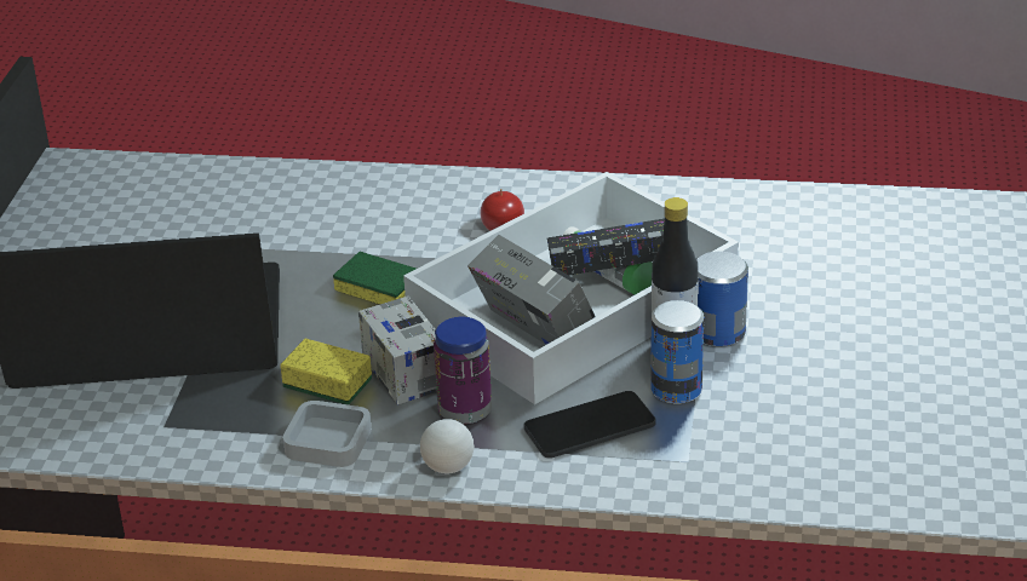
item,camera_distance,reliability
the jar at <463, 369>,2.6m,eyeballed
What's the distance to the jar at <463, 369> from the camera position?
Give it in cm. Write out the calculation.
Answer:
Physical size ~ 13.5 cm
Opposite edges: (459, 317), (465, 422)
Size in pixels = sqrt((465 - 459)**2 + (422 - 317)**2) = 105 px
Focal length ~ 1980 px
Depth = focal length * physical size / size in pixels = 1980 * 13.5 / 105 = 254.6 cm
